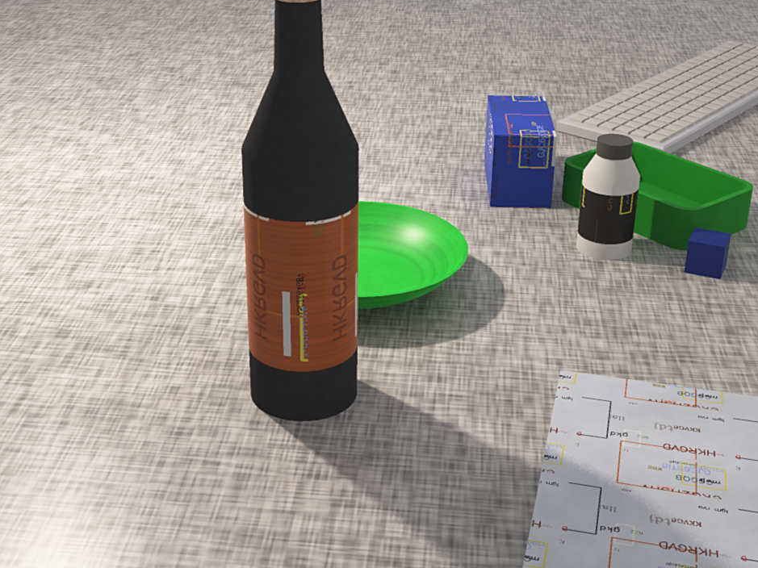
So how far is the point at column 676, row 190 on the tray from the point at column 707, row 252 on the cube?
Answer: ~6.8 inches
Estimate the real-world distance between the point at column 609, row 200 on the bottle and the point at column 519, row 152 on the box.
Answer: ~5 inches
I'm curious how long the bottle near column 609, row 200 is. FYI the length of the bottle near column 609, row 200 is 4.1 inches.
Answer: 4.1 inches
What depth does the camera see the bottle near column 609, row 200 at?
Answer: ~37.9 inches
